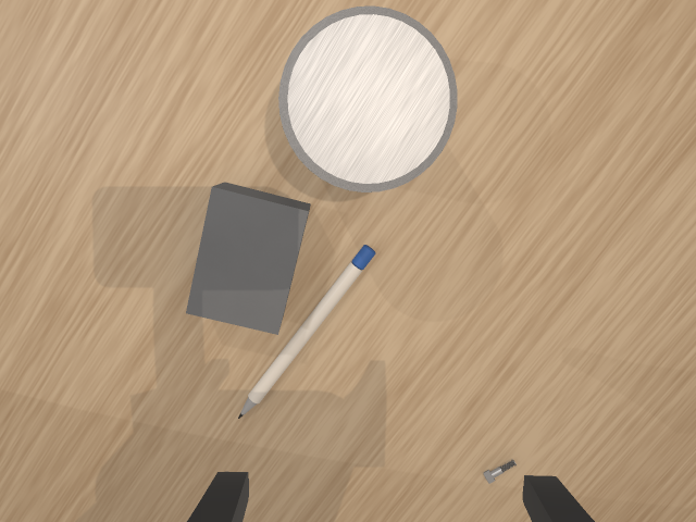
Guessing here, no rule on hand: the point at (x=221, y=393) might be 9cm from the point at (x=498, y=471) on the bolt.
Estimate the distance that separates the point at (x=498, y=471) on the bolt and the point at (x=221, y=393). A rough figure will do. about 20cm
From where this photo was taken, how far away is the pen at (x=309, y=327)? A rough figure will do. about 34cm
